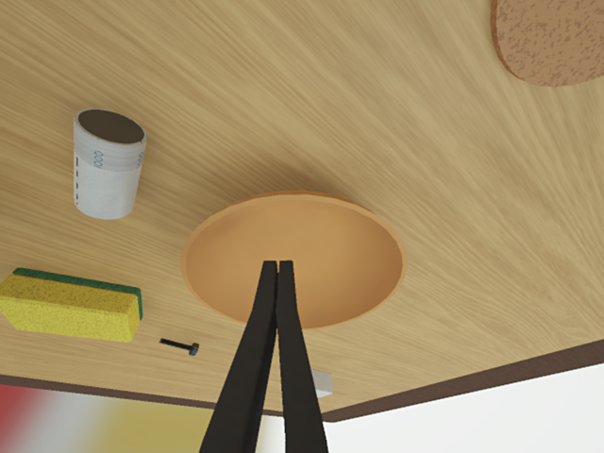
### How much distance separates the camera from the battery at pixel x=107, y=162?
0.107 meters or so.

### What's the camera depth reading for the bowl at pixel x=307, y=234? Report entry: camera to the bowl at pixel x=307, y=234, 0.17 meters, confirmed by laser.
That's 0.17 meters.

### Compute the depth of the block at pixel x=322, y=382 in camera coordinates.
The depth is 0.378 meters.

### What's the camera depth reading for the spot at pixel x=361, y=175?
0.143 meters.

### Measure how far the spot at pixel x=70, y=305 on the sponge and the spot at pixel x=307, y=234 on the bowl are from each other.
Straight line: 0.194 meters.

